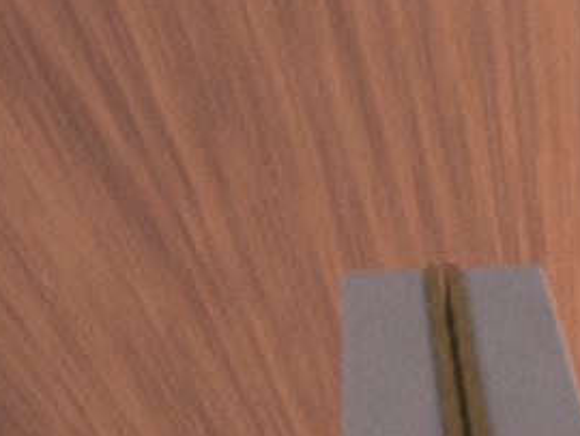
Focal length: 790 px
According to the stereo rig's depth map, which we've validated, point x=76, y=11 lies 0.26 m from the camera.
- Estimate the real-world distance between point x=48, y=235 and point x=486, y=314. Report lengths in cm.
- approx. 24.8cm
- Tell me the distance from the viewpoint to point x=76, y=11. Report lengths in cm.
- 26cm
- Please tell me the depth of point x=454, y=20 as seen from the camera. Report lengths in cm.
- approx. 25.3cm
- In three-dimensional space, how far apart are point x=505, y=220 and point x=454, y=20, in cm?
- approx. 9.4cm
